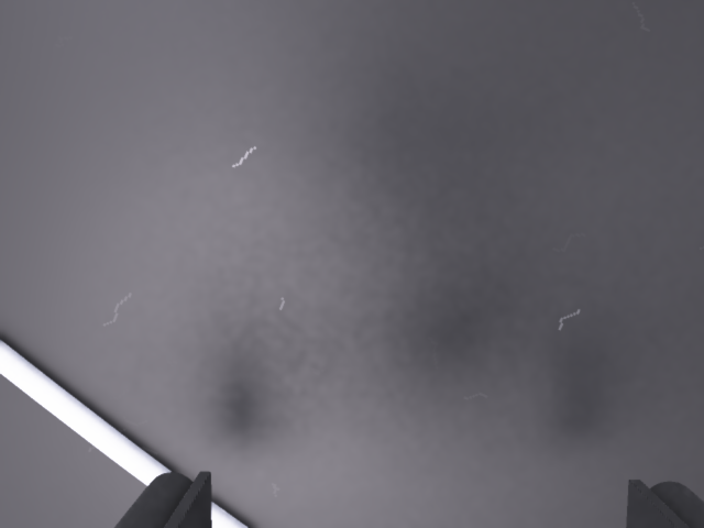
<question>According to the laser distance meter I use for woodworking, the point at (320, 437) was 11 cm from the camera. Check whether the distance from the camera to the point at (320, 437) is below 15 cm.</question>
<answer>yes</answer>
